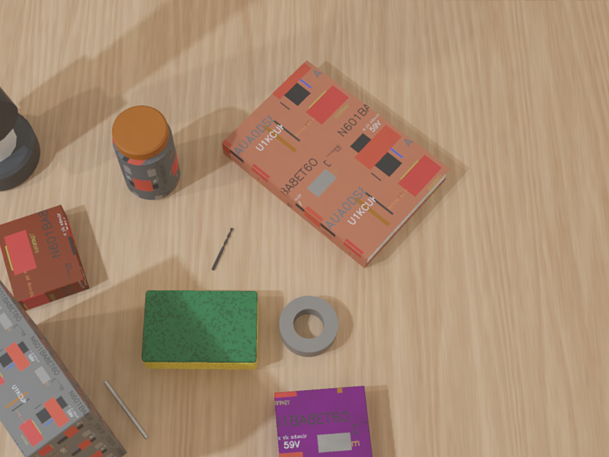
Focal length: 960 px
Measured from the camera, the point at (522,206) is 105.9 cm away.
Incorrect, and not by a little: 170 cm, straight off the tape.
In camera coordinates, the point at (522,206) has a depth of 170 cm.
